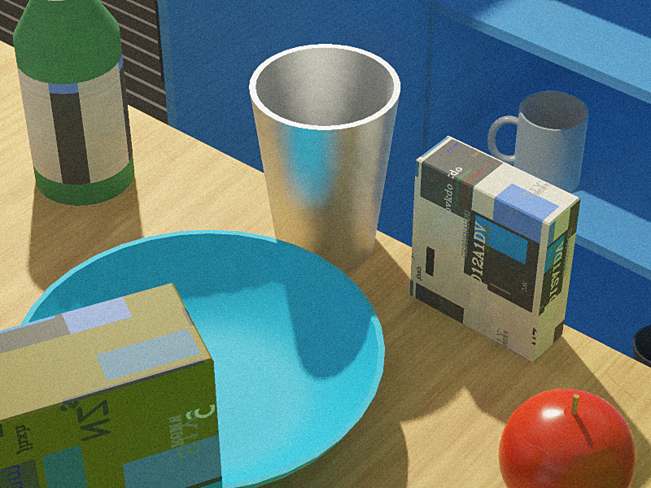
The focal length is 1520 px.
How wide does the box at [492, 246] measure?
About 83 millimetres across.
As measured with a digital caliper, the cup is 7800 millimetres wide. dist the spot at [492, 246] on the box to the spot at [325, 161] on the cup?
Around 91 millimetres.
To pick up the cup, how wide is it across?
About 65 millimetres, going by the photo. Is 7800 millimetres a typo?
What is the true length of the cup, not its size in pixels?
Around 105 millimetres long.
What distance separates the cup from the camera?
740 millimetres, roughly.
